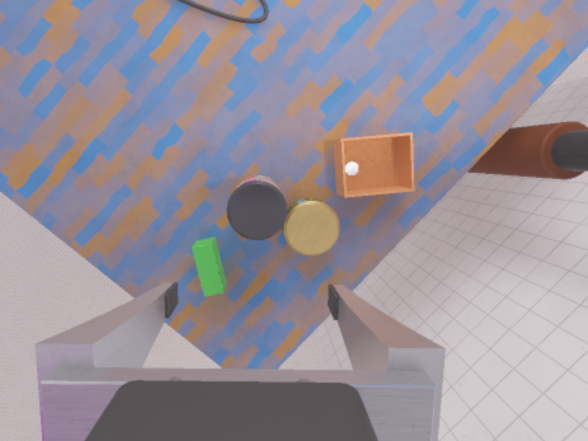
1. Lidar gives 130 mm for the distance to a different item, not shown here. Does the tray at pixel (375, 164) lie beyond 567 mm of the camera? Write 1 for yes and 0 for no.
0
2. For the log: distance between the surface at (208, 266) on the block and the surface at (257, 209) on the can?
144 mm
